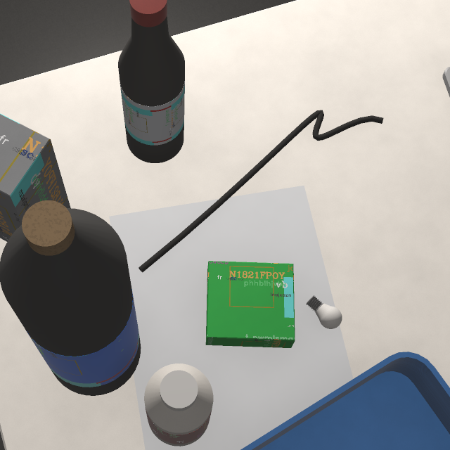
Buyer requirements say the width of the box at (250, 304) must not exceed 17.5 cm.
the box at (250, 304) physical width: 8.1 cm
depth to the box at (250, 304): 77.4 cm
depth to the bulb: 78 cm
